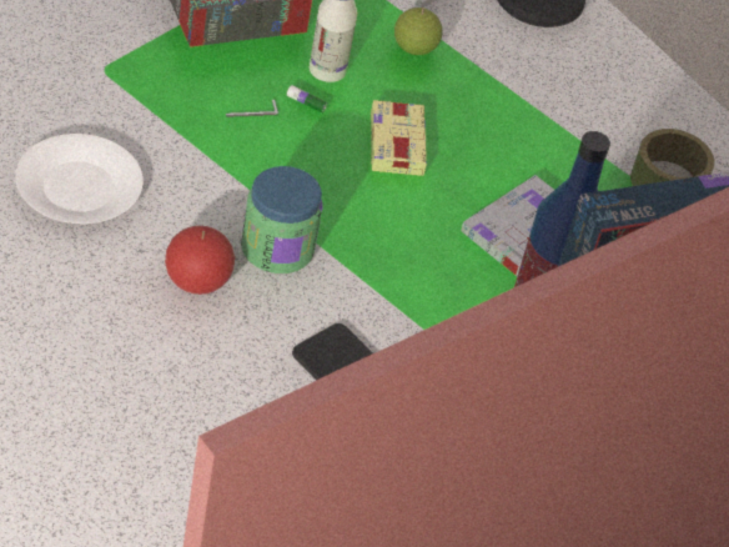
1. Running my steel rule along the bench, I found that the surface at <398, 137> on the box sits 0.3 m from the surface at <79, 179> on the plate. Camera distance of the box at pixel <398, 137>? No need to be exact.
roughly 1.9 m
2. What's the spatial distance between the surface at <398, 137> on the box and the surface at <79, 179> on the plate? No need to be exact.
0.3 m
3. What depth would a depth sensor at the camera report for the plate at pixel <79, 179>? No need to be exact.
roughly 1.8 m
